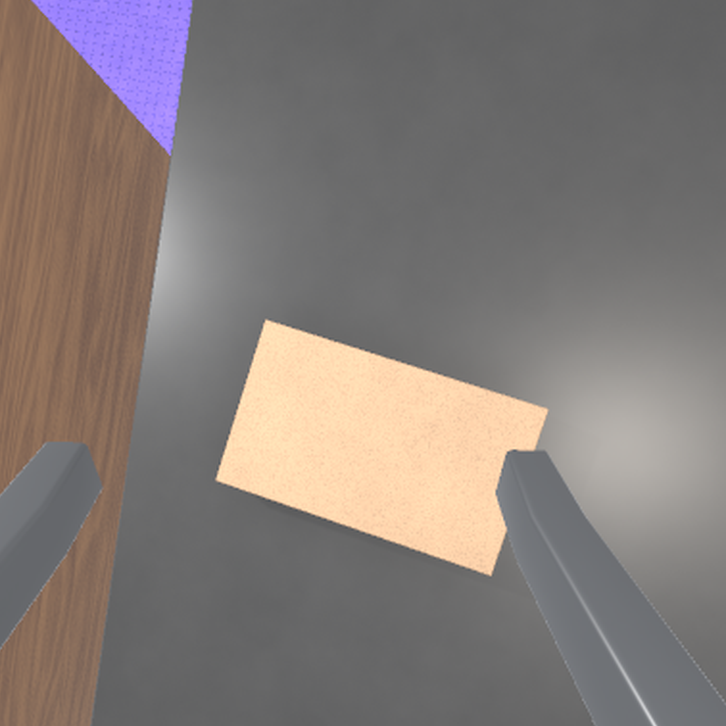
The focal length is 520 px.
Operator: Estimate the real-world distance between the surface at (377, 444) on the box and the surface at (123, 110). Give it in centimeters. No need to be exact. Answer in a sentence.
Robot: I get 82cm.
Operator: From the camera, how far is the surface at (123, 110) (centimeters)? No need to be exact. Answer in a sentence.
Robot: The depth is 90cm.
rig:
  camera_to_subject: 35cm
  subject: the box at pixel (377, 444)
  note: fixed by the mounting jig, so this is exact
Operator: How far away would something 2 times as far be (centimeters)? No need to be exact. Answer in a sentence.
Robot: That would be 70cm.
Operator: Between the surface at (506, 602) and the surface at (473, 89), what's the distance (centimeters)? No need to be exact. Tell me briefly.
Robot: 37cm
